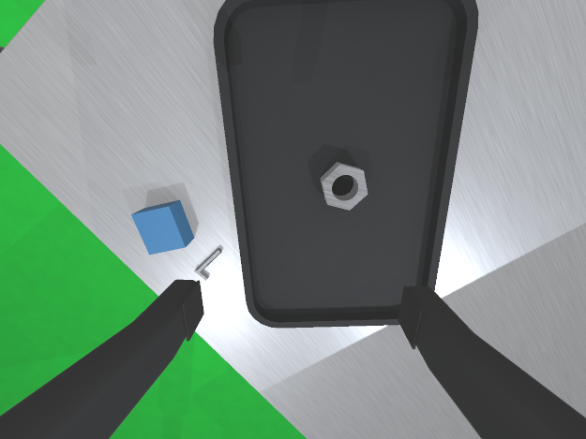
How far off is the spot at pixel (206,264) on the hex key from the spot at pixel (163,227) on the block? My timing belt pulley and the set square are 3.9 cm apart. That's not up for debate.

Approximately 5.2 cm.

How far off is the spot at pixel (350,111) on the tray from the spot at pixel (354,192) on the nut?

Approximately 6.1 cm.

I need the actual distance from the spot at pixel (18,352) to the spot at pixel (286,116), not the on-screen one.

Approximately 170.6 cm.

